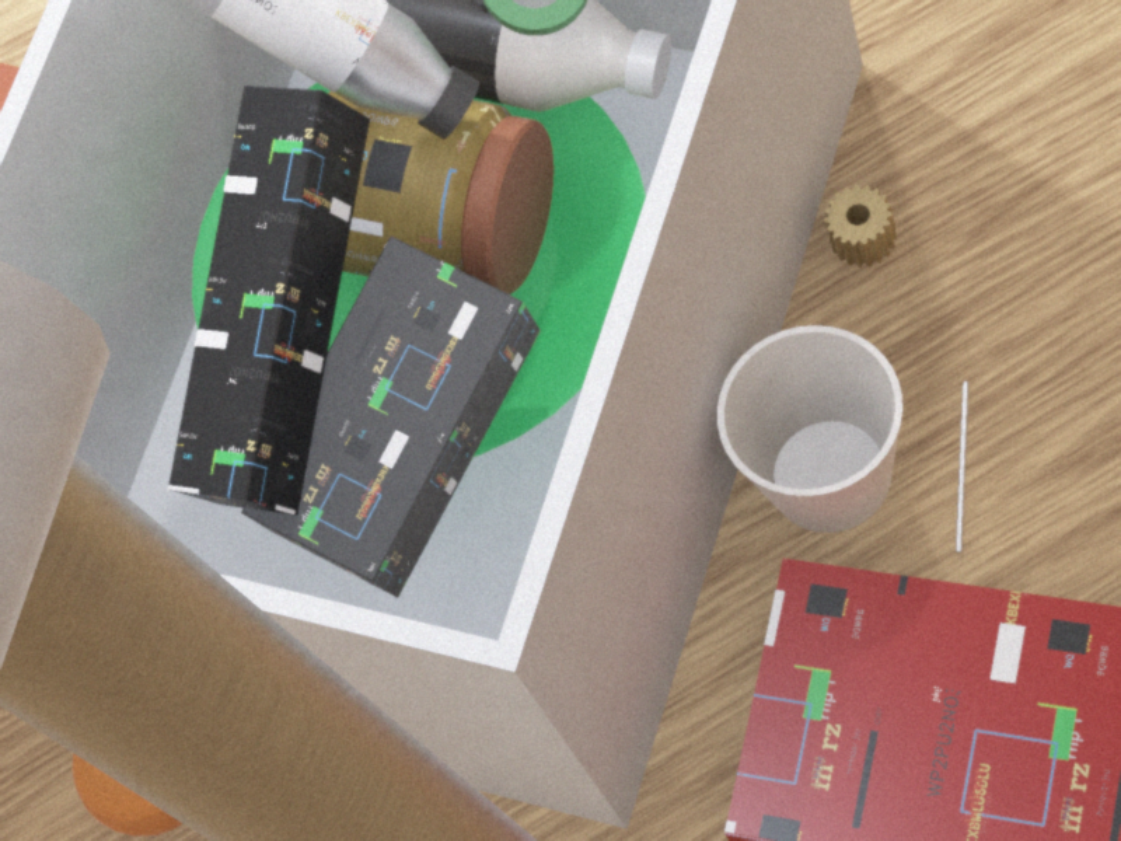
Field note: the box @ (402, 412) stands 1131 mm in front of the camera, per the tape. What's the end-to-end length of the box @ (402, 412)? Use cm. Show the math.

Depth ≈ 113.1 cm (from the question)
Edge pixels: (319, 555), (469, 274)
Span in pixels = √((469 - 319)² + (555 - 274)²) = 319 px
Focal length ≈ 2670 px
Actual span = depth · span in pixels / focal length = 113.1 · 319 / 2670 = 13.5 cm
